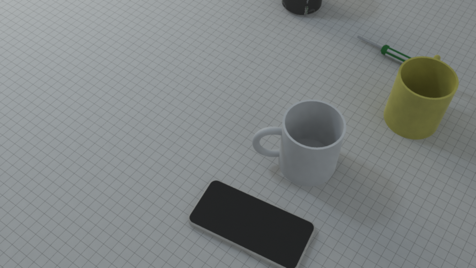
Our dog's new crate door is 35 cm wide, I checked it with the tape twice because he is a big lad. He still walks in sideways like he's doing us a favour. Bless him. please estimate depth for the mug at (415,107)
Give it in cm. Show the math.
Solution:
Physical size ≈ 12.4 cm
Edge pixels: (399, 135), (439, 55)
Size in pixels = √((439 - 399)² + (135 - 55)²) = 89 px
Focal length ≈ 520 px
Depth = focal length · physical size / size in pixels = 520 · 12.4 / 89 = 72.4 cm
